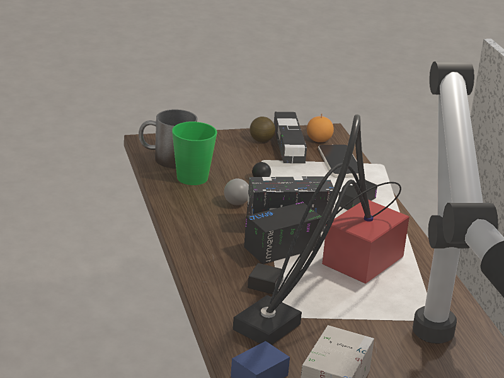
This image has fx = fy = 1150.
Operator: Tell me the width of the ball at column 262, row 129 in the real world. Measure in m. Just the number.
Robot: 0.05
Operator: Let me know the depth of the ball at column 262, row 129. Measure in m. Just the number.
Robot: 2.52
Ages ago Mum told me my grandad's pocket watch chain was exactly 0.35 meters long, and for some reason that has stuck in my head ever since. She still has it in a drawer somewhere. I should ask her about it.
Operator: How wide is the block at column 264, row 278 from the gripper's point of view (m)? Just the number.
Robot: 0.05
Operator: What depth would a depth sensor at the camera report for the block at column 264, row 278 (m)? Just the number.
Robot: 2.01
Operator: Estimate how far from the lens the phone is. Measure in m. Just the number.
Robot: 2.5
